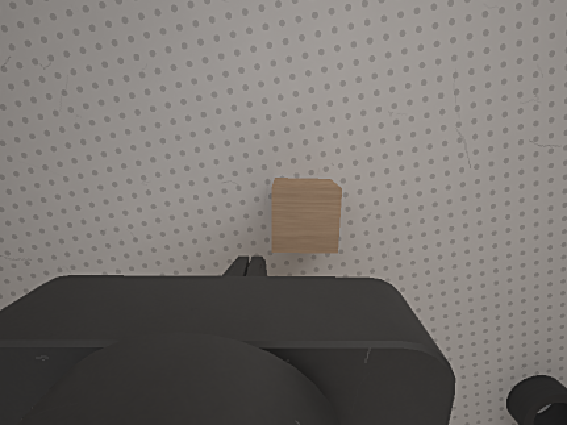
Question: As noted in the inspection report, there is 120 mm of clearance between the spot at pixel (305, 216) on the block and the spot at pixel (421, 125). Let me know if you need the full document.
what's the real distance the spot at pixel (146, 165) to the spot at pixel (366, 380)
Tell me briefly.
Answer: It comes to 222 mm.

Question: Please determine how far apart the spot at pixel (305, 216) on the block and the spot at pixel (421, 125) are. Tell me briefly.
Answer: Straight line: 120 mm.

